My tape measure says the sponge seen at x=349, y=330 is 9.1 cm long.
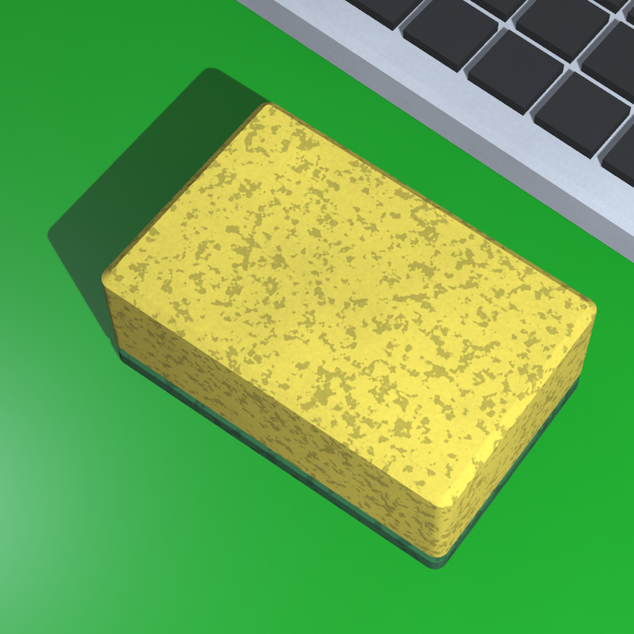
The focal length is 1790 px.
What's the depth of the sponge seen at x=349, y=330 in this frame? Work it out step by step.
True span = 9.1 cm (given)
Edge pixels: (167, 203), (531, 448)
Span in the image = sqrt((531 - 167)**2 + (448 - 203)**2) = 439 px
Depth = focal length * true span / span in the image = 1790 * 9.1 / 439 = 37.1 cm
